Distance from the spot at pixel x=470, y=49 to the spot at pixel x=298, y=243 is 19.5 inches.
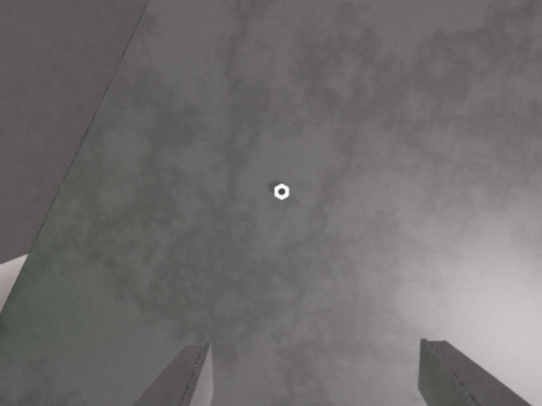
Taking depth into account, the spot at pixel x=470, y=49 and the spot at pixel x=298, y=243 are 19.5 inches apart.
